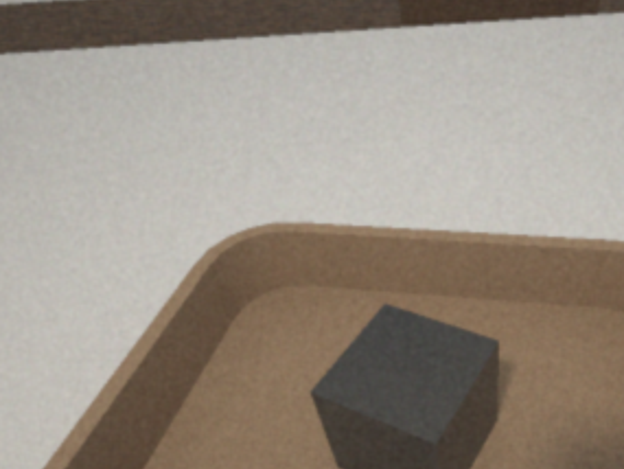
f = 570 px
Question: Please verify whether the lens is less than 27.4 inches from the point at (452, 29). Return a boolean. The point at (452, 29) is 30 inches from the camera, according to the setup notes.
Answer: false

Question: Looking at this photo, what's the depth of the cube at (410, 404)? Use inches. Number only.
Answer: 8.7

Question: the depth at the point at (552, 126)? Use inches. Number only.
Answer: 20.5

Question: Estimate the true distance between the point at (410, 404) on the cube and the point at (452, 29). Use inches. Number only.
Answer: 25.5

